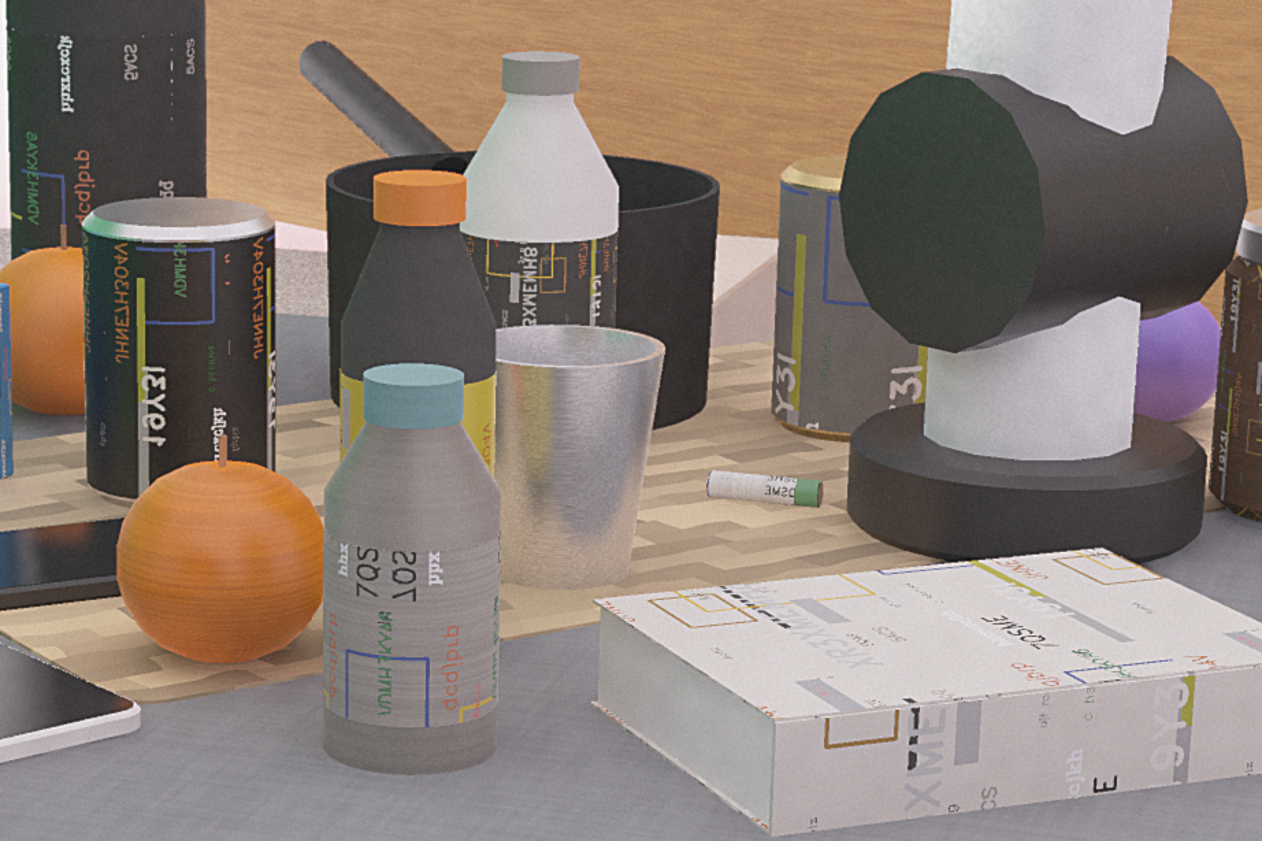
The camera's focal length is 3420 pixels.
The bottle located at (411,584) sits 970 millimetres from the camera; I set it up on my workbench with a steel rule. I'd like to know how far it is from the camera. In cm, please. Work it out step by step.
Depth ≈ 97.0 cm (from the question)
There's nothing to calculate: the depth is 97.0 cm.
